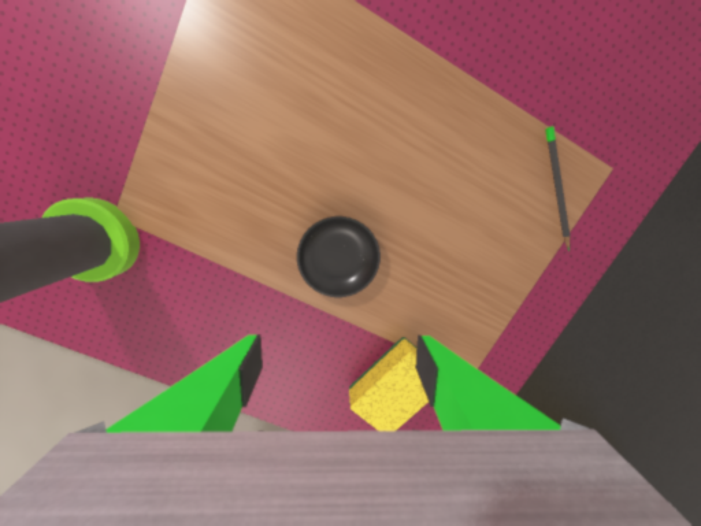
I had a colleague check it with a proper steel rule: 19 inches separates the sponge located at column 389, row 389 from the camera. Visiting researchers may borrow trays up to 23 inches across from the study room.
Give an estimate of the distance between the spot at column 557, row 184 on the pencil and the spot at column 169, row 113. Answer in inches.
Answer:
22.4 inches.
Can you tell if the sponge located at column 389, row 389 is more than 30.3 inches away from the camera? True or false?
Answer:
False.
